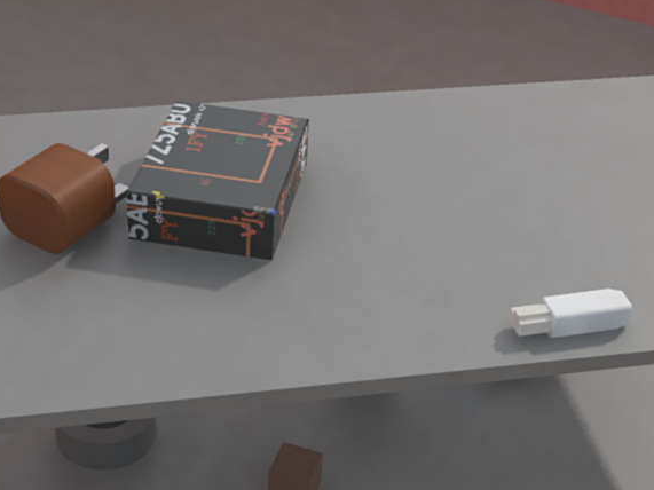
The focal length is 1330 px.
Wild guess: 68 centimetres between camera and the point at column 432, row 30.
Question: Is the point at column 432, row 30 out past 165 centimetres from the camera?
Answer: yes

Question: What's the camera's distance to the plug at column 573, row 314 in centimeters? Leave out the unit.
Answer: 58

